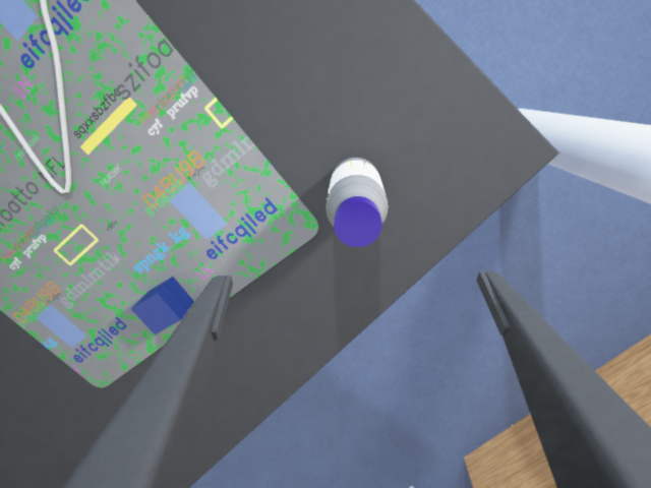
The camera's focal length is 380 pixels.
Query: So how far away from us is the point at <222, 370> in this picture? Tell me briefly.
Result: Looks like 43.4 centimetres.
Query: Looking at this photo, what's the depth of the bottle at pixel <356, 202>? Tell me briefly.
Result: Maybe 23 centimetres.
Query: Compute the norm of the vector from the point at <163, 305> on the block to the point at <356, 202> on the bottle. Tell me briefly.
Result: About 23.3 centimetres, straight-line.
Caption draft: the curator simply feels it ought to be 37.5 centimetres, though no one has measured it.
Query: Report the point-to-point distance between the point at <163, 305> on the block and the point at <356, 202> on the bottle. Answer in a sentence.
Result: They're about 23.3 centimetres apart.
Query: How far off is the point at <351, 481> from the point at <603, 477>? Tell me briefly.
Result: Roughly 153.8 centimetres.
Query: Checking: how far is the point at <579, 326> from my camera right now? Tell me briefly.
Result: Depth: 108 centimetres.
